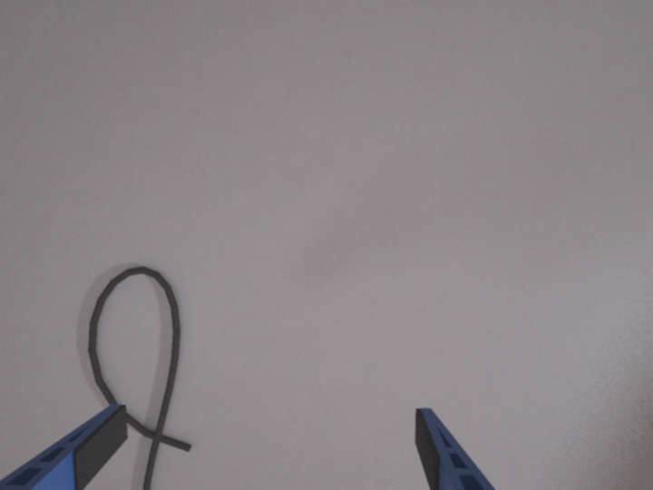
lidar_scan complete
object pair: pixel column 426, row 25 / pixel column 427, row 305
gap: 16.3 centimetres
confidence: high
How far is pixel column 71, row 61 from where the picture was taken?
25.6 centimetres

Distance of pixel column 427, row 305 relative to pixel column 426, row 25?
16.3 centimetres

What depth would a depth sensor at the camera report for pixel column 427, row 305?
27 centimetres

